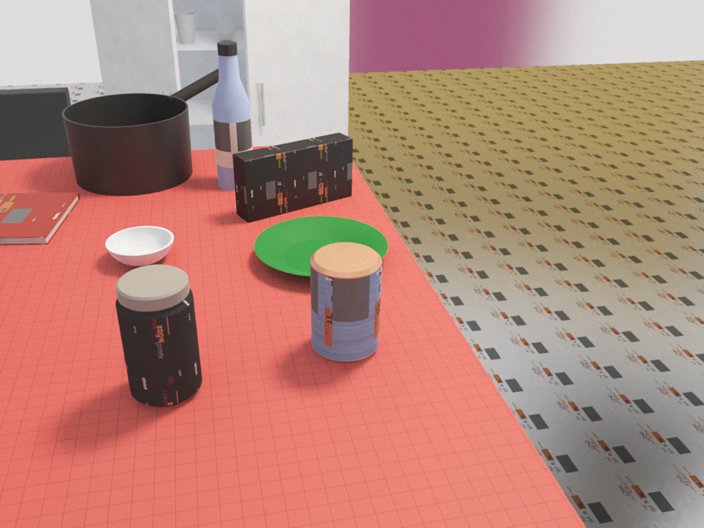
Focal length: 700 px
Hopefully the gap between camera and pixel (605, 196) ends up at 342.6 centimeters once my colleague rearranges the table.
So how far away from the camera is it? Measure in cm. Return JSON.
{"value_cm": 336.8}
